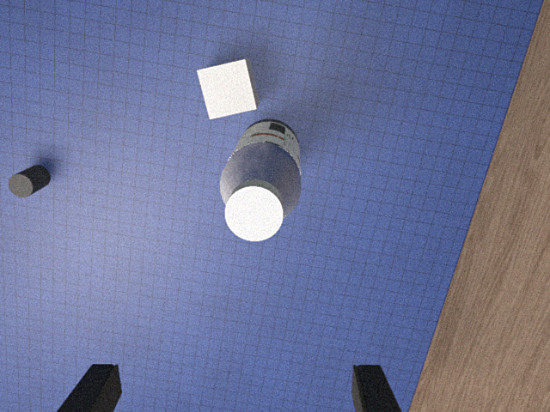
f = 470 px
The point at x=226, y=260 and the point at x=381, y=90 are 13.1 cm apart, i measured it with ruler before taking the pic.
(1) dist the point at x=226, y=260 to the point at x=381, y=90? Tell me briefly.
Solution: From what you told me, 13.1 cm.
